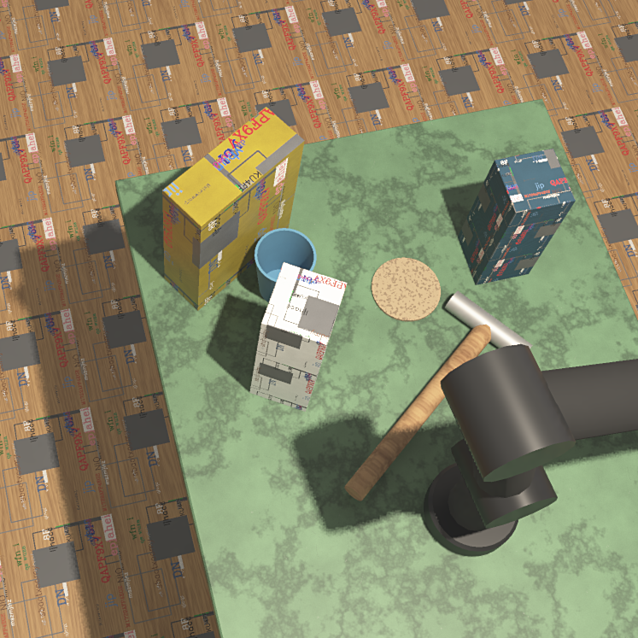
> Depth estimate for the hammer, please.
1344 mm.
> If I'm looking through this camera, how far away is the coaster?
1424 mm.
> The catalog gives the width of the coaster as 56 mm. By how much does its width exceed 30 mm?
26 mm.
